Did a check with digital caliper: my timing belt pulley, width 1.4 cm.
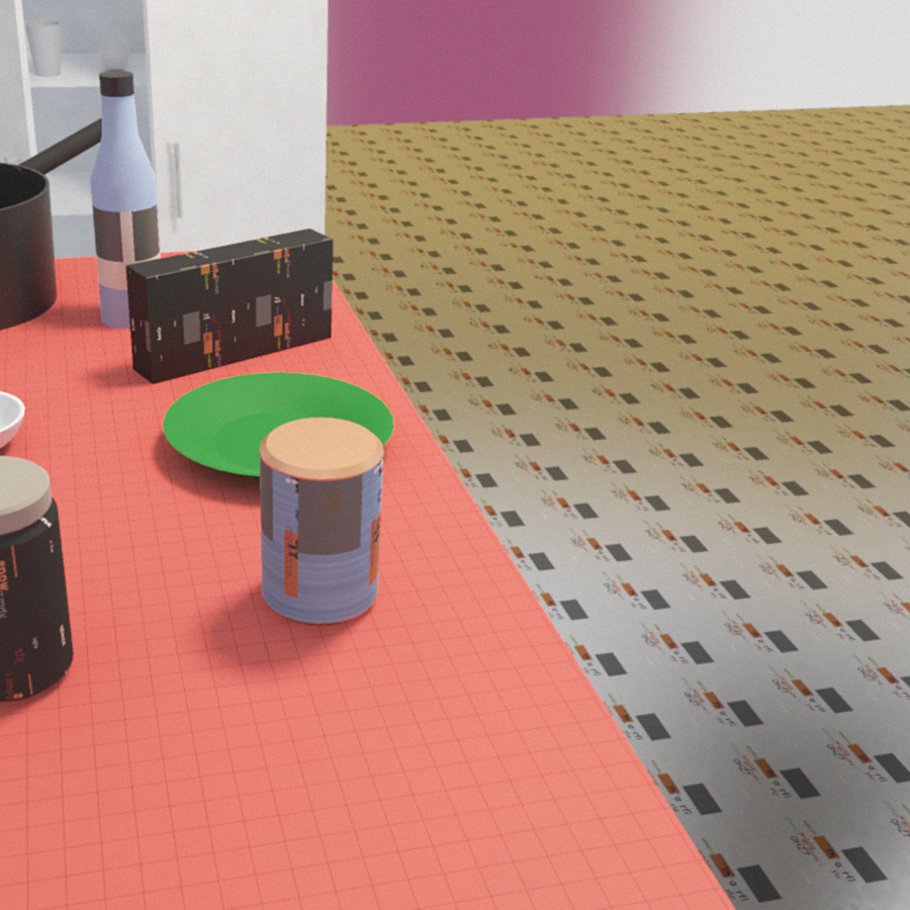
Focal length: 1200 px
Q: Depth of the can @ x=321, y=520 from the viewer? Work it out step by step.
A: Actual span ≈ 7.1 cm
Opposite edges: (261, 521), (380, 521)
Span in pixels = 380 - 261 = 119 px
Depth = focal length * actual span / span in pixels = 1200 * 7.1 / 119 = 71.6 cm
